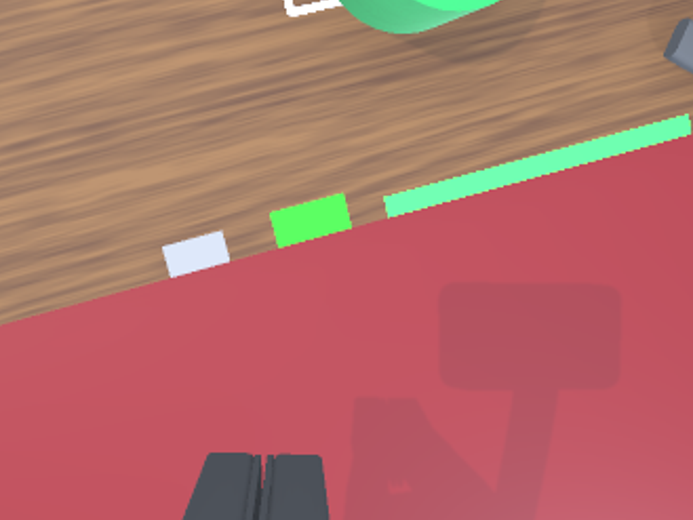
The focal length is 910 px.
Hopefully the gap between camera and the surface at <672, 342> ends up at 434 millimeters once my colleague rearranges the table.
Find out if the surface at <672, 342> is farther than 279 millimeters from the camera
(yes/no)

Yes.

